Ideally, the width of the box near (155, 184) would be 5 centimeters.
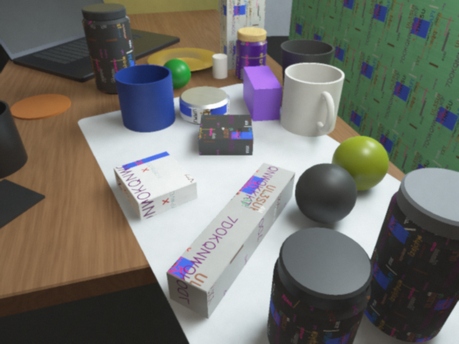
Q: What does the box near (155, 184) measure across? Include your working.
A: Distance: about 43.9 cm
Opposite edges: (124, 195), (185, 171)
Size in pixels = sqrt((185 - 124)^2 + (195 - 171)^2) = 66 px
Focal length: about 360 px
Physical size = distance * size in pixels / focal length = 43.9 * 66 / 360 = 8.0 cm
